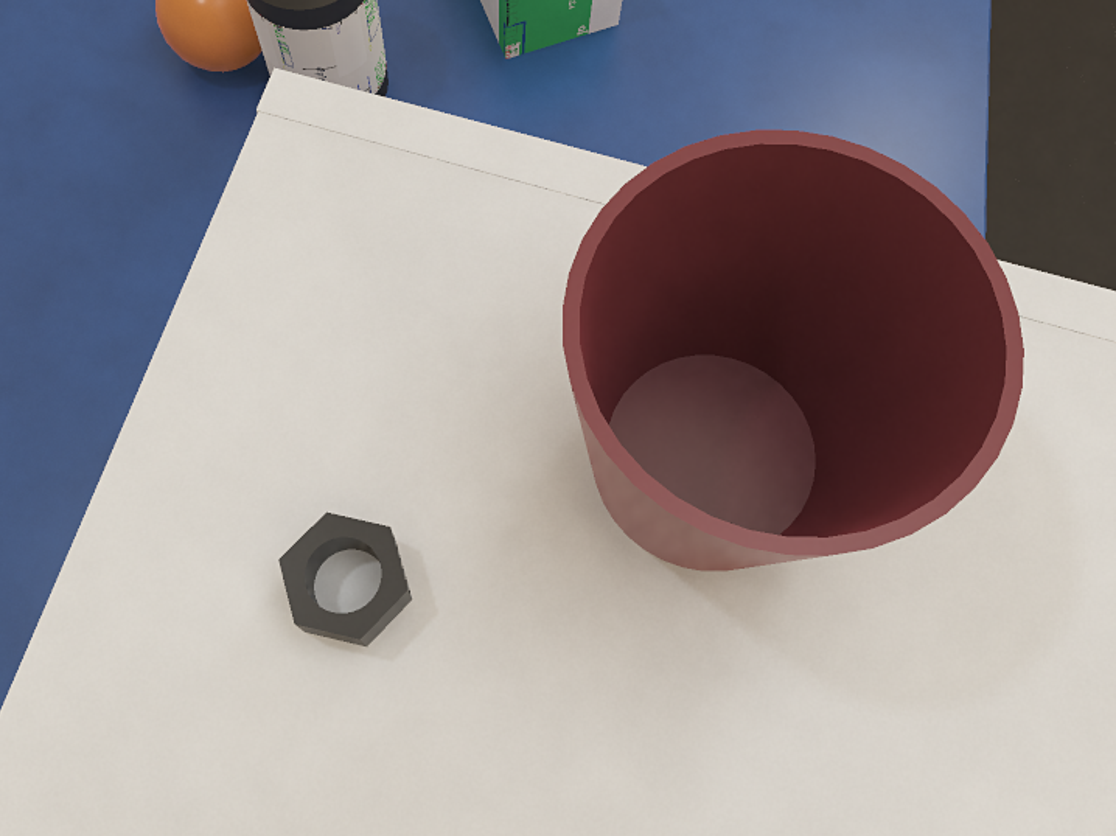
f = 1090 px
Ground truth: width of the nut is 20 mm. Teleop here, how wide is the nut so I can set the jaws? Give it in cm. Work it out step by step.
True size = 2.0 cm, as given
So the width is 2.0 cm.
